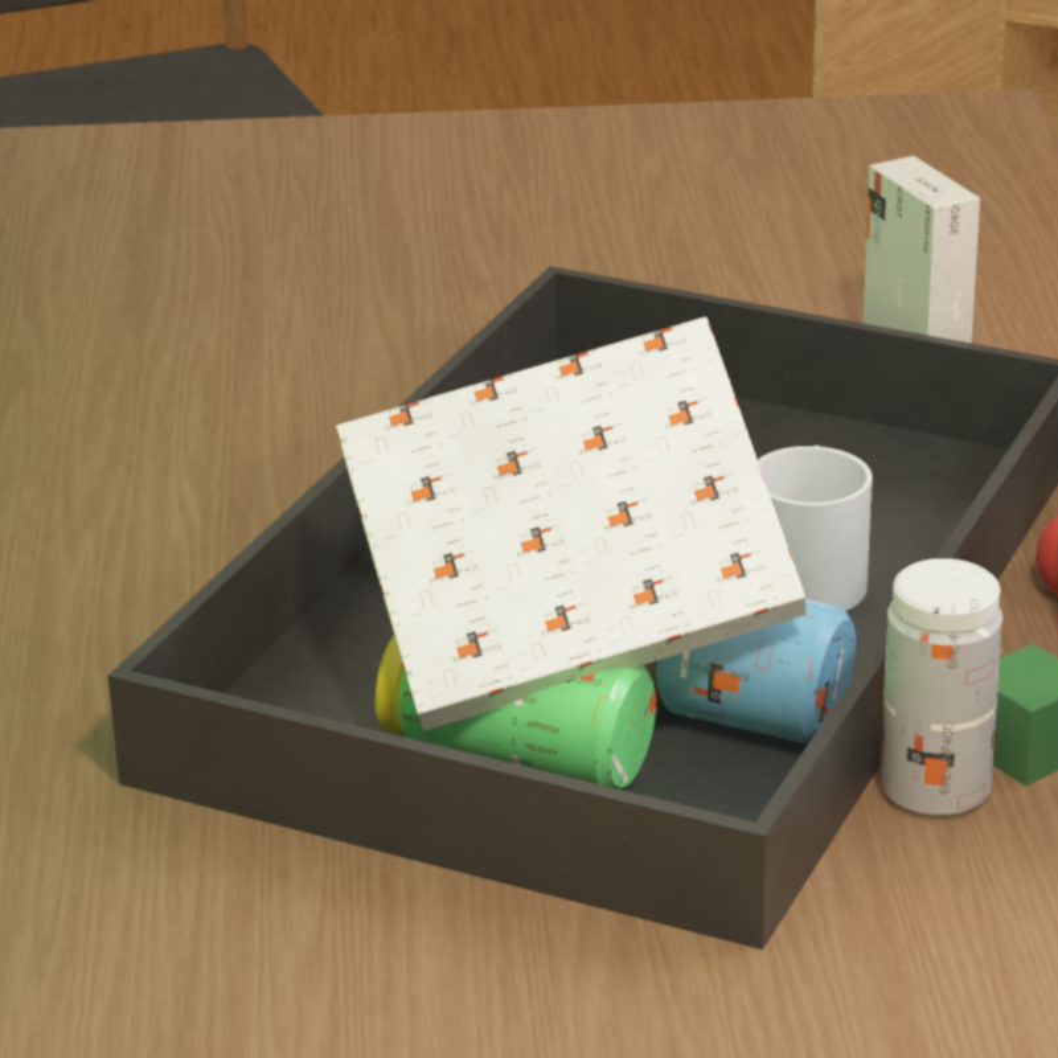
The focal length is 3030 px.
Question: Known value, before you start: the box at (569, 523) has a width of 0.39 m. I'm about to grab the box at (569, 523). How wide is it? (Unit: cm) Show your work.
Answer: Real span ≈ 39.0 cm, as given
No estimate is needed, so the answer is 39.0 cm.
